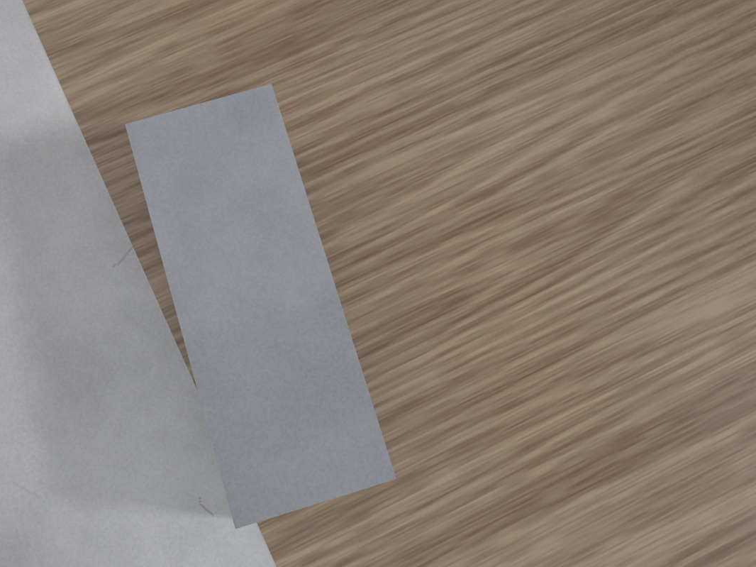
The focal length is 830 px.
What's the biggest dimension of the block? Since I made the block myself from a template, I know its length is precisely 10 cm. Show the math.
Real size = 10.0 cm (from the question)
So the length is 10.0 cm.
